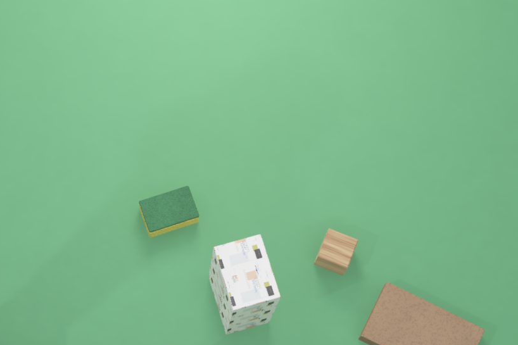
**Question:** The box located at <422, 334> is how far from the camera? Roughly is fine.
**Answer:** Approx. 176 centimetres

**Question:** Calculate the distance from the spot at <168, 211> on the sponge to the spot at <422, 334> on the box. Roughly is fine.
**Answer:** Approx. 45 centimetres

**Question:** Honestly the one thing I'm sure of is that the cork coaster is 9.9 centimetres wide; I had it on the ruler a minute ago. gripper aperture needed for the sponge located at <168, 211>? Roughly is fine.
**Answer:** Approx. 6 centimetres

